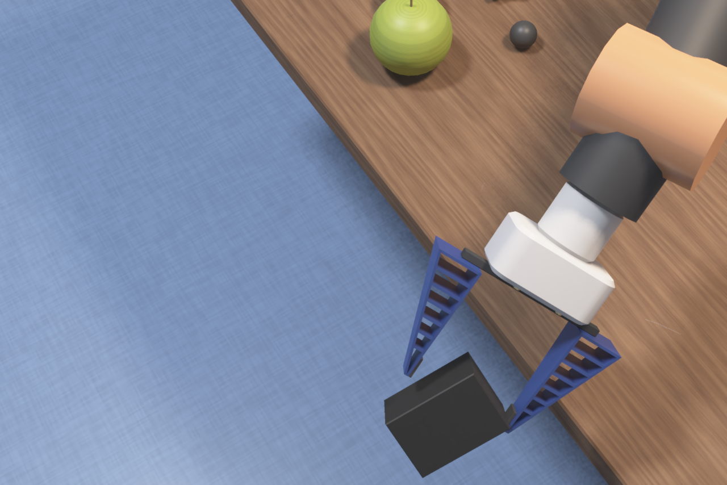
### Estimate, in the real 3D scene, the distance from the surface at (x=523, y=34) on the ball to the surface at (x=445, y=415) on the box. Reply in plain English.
About 44.6 centimeters apart.

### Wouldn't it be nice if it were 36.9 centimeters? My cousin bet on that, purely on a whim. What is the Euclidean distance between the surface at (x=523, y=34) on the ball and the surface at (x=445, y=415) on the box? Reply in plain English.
Somewhere around 44.6 centimeters.

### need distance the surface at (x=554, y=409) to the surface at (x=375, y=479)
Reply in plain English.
66.9 centimeters

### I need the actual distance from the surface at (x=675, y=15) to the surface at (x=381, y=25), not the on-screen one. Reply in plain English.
That's roughly 35.3 centimeters.

